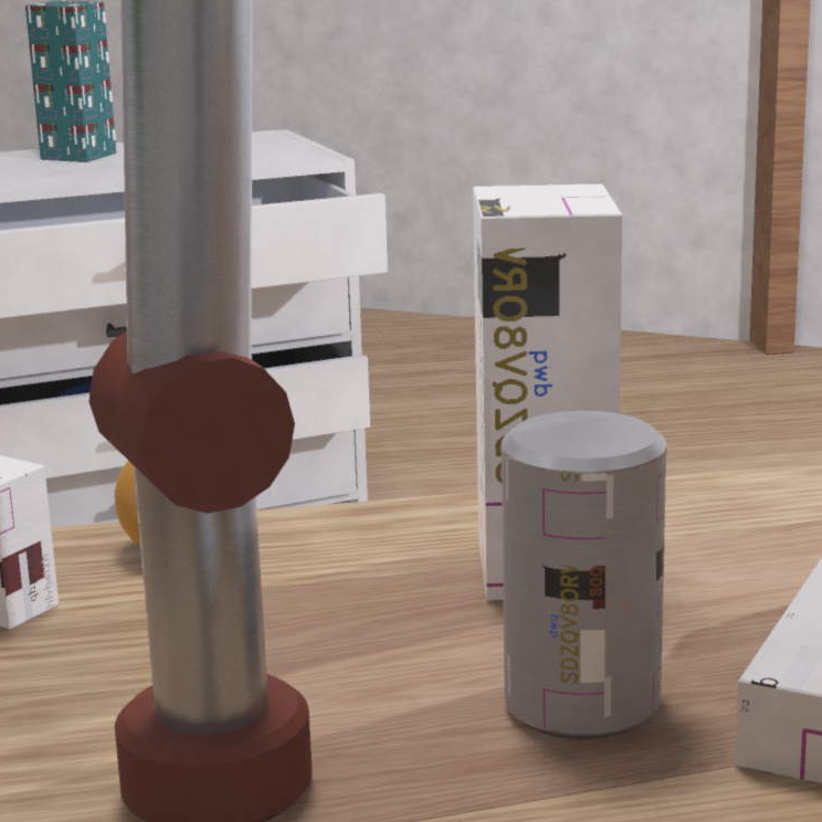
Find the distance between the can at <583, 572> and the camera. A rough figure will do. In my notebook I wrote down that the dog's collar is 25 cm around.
68 cm
